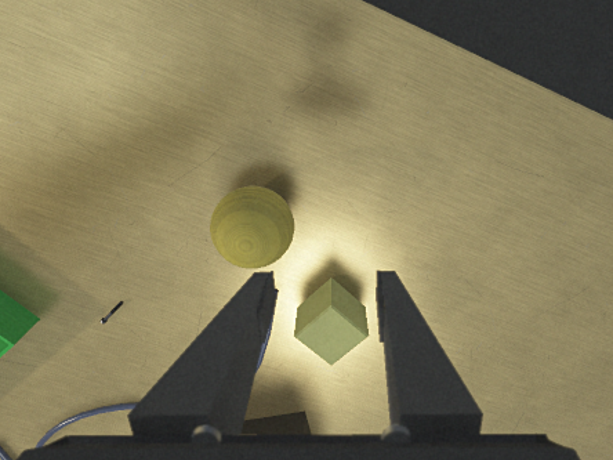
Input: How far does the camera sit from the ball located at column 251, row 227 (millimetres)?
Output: 276 mm.
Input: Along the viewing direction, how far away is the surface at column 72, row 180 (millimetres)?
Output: 328 mm.
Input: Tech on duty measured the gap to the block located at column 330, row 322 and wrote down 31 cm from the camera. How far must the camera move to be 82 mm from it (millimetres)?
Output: 228 mm.
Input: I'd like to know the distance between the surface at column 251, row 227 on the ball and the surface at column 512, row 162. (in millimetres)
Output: 186 mm.
